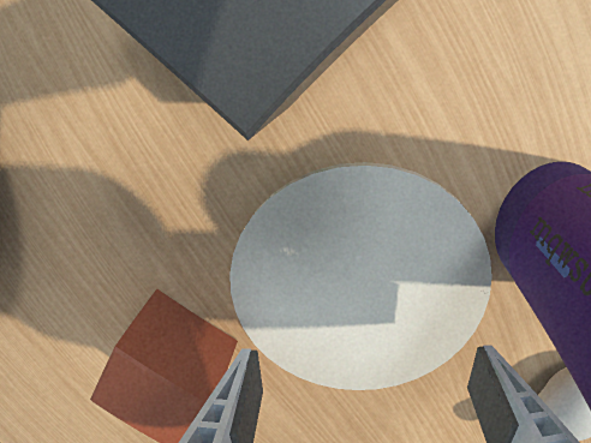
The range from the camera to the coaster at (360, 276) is 13 cm.
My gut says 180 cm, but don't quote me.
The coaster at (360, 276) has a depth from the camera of 13 cm.
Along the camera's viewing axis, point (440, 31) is 10 cm out.
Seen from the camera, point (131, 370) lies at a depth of 12 cm.
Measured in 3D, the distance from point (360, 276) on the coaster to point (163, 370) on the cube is 7 cm.
